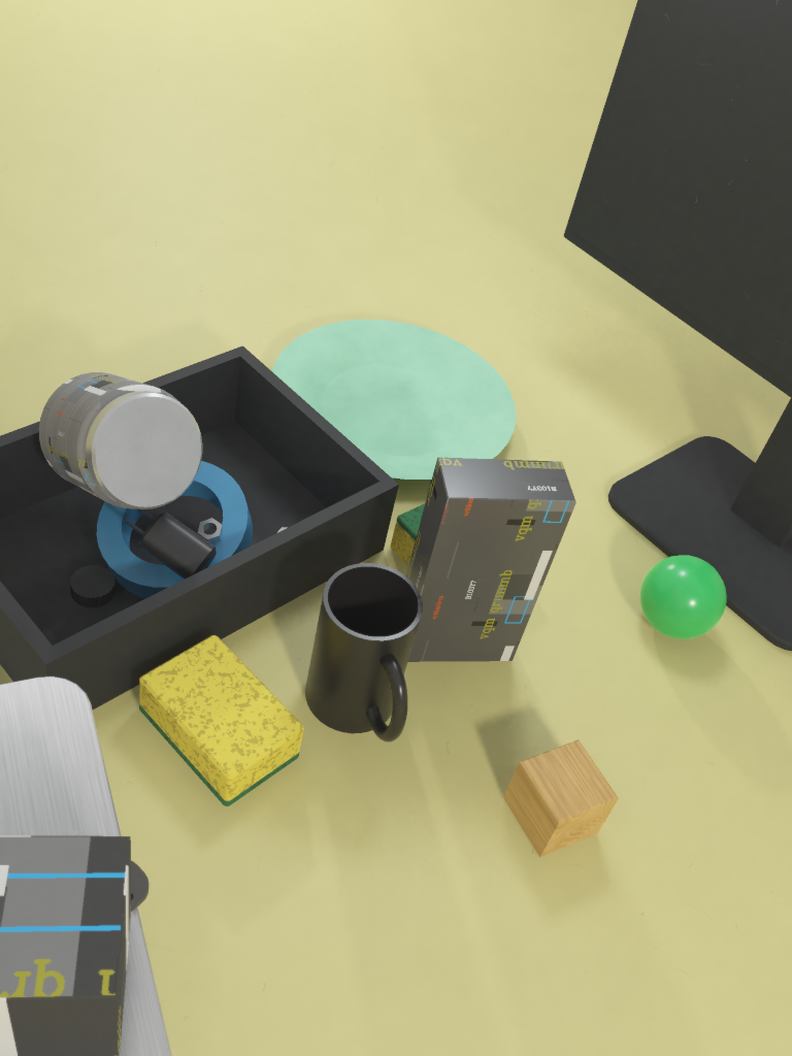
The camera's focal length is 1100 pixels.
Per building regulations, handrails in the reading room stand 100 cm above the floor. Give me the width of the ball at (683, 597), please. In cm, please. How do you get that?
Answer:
Depth ≈ 85.4 cm
Edges: (653, 566), (713, 627)
Size in the image = √((713 − 653)² + (627 − 566)²) = 86 px
Real size = depth × size in the image ÷ focal length = 85.4 × 86 ÷ 1100 = 6.7 cm
